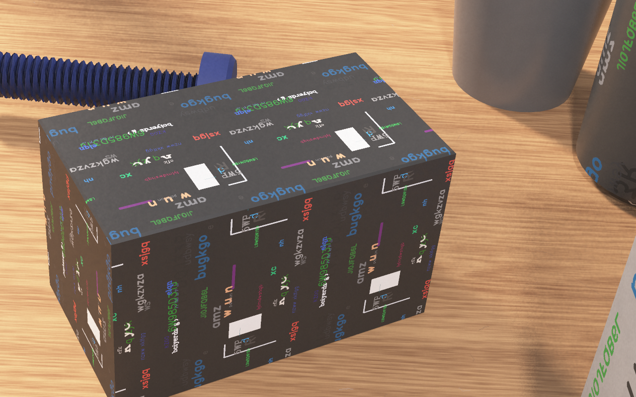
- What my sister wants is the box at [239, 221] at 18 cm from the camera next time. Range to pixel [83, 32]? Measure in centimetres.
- Around 56 cm.
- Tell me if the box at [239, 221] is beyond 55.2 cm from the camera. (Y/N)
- N.
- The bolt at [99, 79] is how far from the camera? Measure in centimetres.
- Around 48.5 cm.
